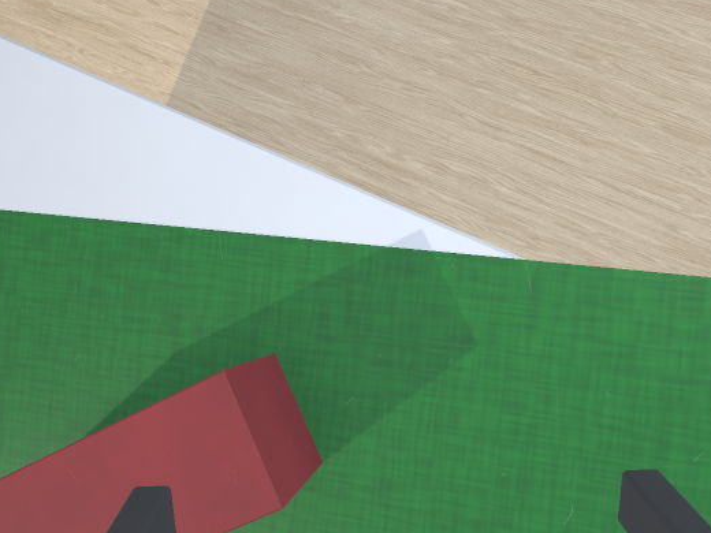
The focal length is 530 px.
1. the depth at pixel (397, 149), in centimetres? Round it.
92
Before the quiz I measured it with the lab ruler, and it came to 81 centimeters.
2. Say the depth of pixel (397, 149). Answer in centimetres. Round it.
81
